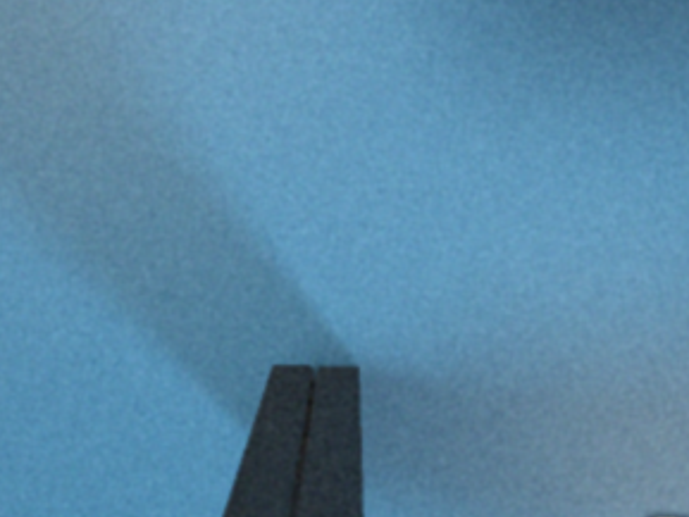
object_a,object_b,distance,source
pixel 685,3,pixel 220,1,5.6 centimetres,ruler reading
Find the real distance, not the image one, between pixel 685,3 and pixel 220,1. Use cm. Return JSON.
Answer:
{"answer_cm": 5.6}
